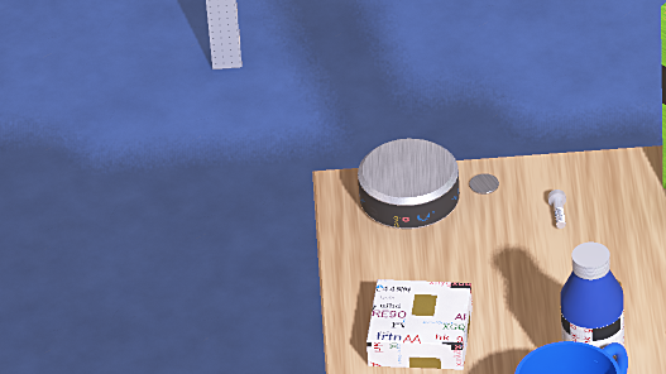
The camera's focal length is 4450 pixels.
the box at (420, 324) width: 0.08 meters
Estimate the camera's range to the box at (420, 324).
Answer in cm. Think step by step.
Physical size = 8.0 cm (as stated)
Edges: (370, 322), (470, 326)
Apparent size = √((470 - 370)² + (326 - 322)²) = 100 px
Distance from the camera = focal length · physical size / apparent size = 4450 · 8.0 / 100 = 356.0 cm
